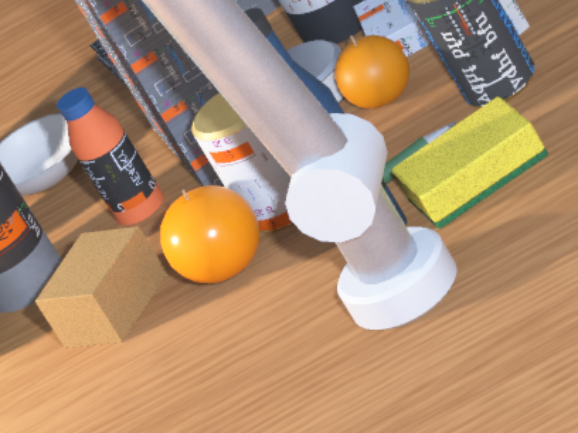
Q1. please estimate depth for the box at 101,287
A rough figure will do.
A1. 4.1 meters from the camera.

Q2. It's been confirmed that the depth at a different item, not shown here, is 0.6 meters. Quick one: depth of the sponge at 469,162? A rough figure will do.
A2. 4 meters.

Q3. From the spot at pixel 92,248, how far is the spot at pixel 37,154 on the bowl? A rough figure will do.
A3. Estimated: 0.3 meters.

